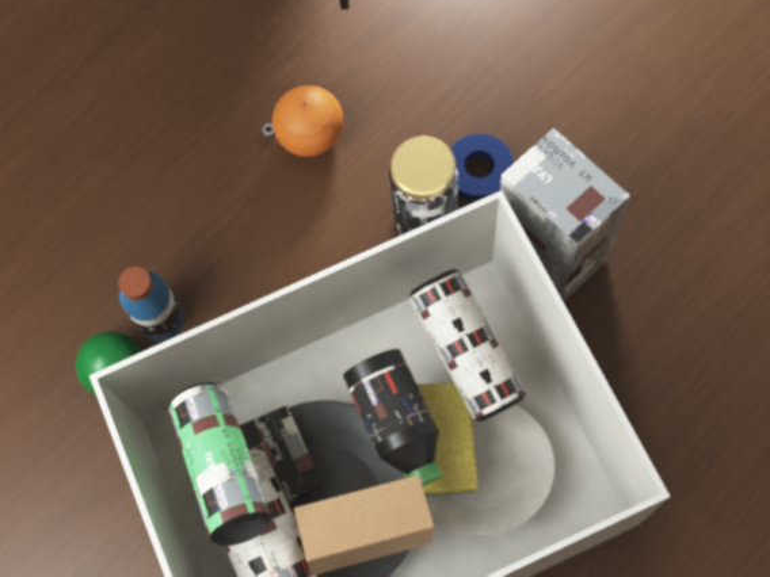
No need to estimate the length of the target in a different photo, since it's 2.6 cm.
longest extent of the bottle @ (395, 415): 12 cm
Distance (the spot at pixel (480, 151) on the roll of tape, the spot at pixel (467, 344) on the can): 27 cm
